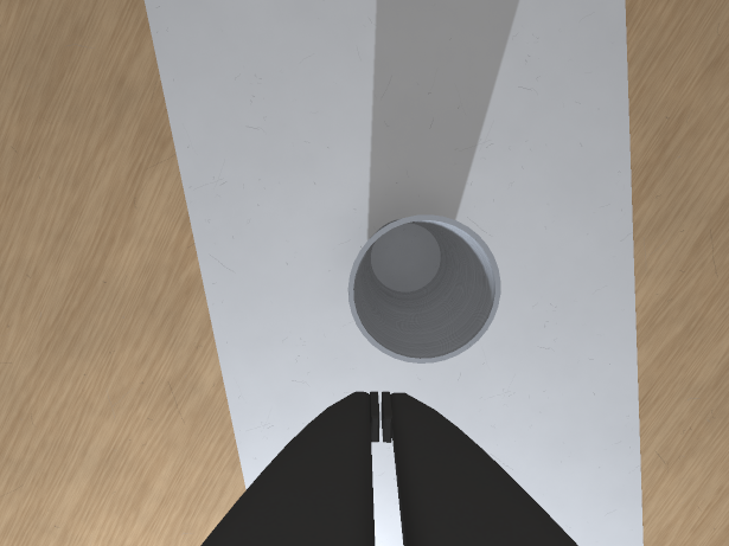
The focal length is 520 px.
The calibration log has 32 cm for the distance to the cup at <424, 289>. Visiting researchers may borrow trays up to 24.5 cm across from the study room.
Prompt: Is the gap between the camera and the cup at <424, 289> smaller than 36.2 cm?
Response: Yes.

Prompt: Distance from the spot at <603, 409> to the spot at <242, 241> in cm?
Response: 26.1

